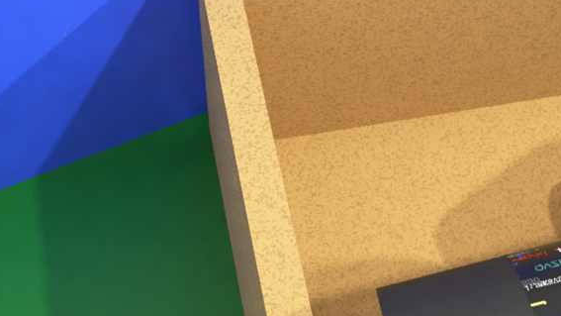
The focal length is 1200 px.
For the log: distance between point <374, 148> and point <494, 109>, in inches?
about 2.4 in
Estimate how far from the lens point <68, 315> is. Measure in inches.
about 19.5 in
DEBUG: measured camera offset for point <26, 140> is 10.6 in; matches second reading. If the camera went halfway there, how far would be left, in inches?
5.3 in
